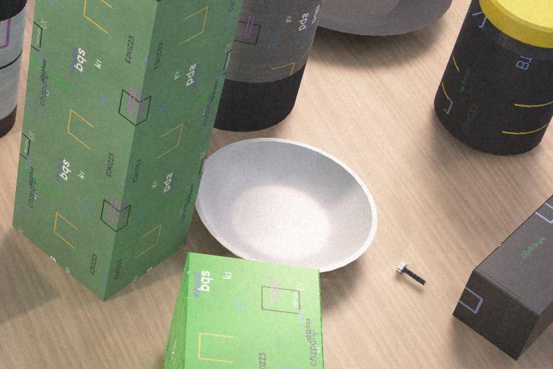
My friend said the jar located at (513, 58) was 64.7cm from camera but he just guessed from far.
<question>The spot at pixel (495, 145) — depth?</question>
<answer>83.9cm</answer>
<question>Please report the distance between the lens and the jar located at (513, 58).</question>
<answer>79.4cm</answer>
